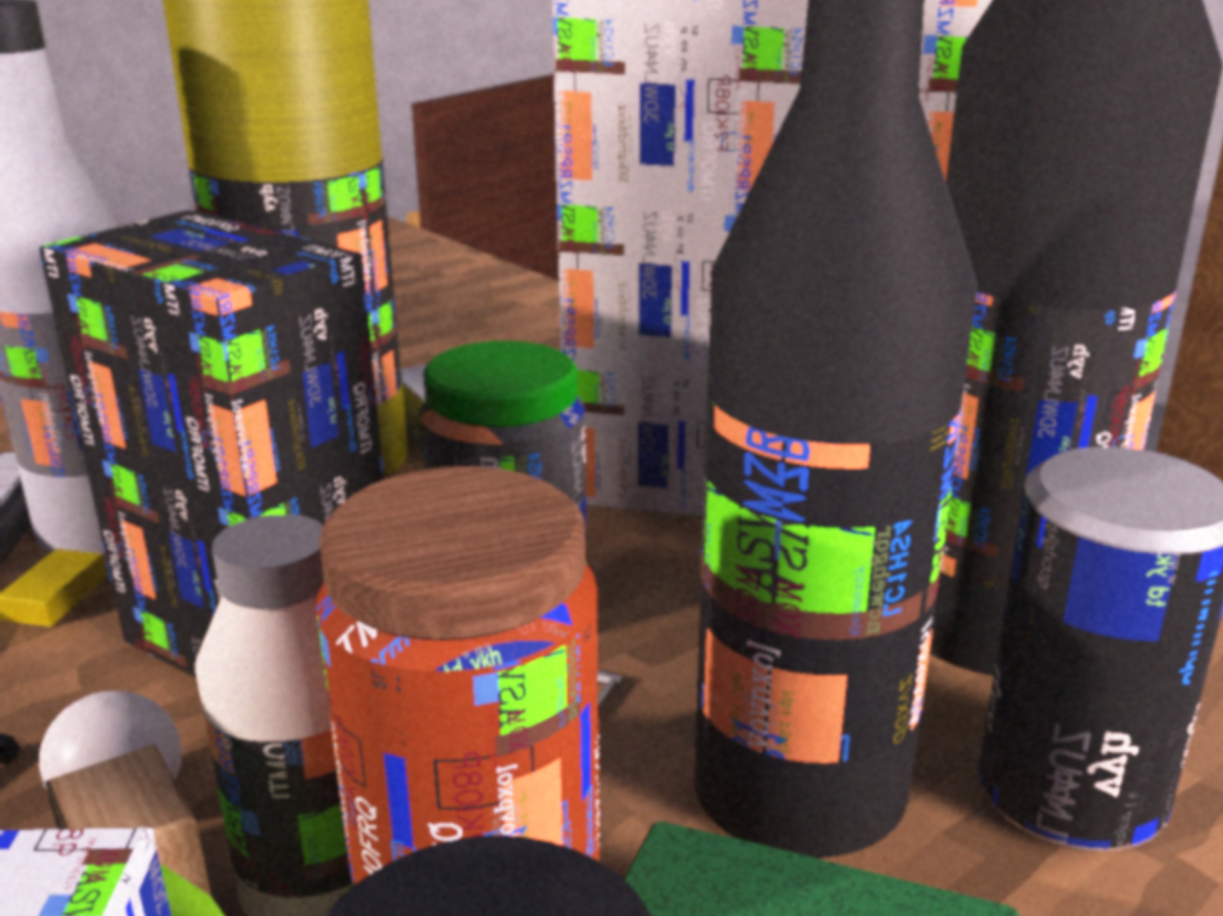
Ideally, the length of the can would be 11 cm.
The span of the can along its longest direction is 13.2 cm.
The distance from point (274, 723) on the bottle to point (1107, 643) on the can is 24.3 cm.
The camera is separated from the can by 38.8 cm.
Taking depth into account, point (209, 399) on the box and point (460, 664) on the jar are 18.7 cm apart.
